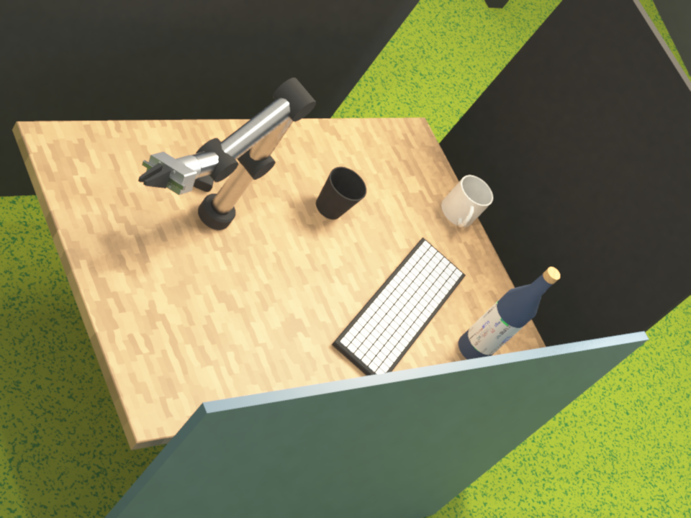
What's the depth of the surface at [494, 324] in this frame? About 9.3 feet
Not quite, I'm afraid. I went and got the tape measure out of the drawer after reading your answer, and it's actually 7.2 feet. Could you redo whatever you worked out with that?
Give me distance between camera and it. 7.2 feet
